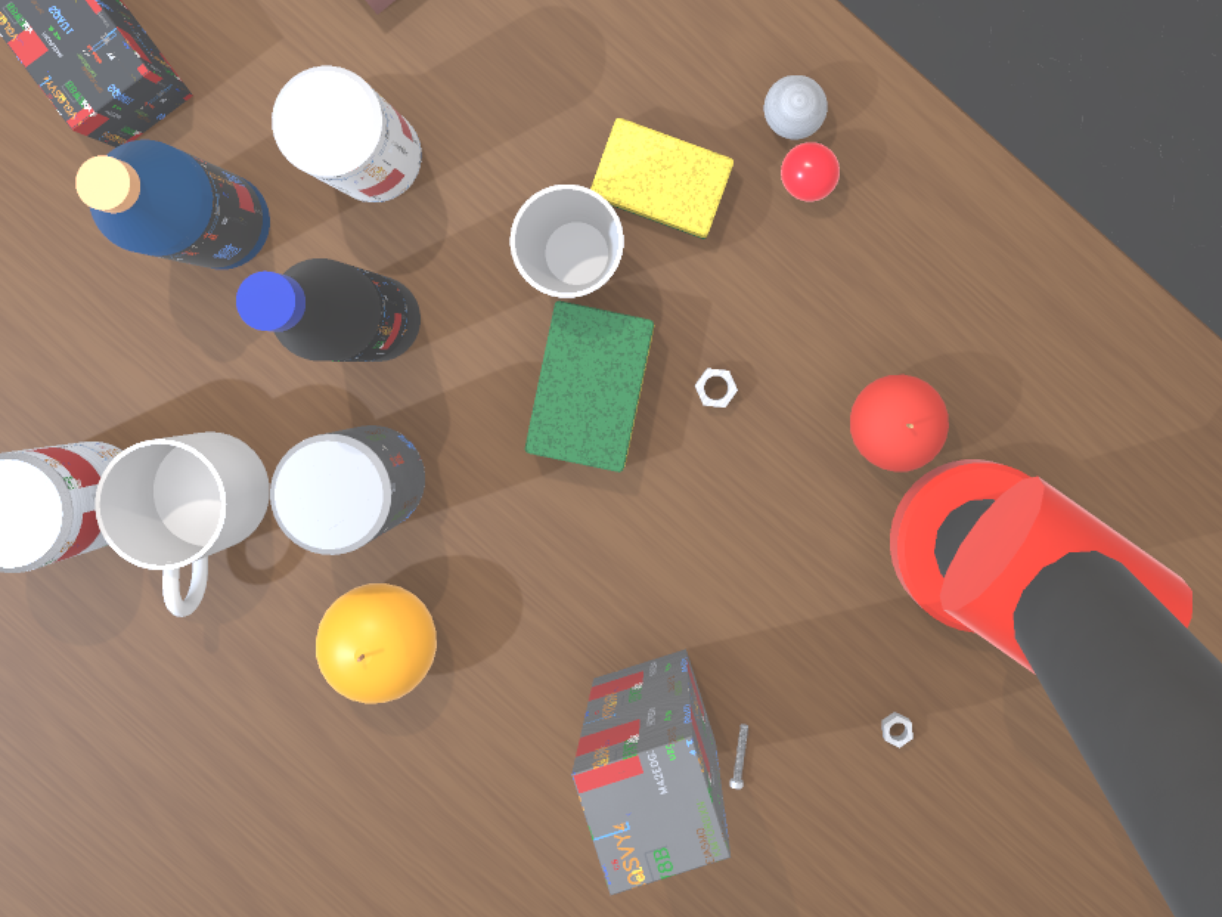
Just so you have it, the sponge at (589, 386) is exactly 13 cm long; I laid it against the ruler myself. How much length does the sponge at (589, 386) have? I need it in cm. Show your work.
Real size = 13.0 cm (as stated)
Answer: 13.0 cm
